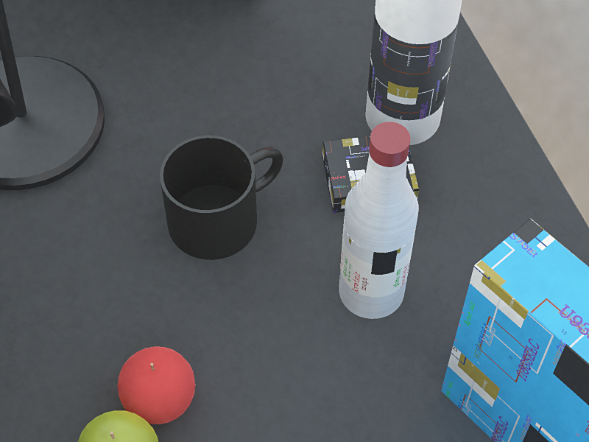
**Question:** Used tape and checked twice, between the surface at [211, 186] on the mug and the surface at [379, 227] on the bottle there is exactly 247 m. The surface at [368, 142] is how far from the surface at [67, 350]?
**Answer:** 345mm

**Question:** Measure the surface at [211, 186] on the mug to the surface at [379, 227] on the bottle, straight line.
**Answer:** About 247mm, going by the photo. Is 247 m a typo?

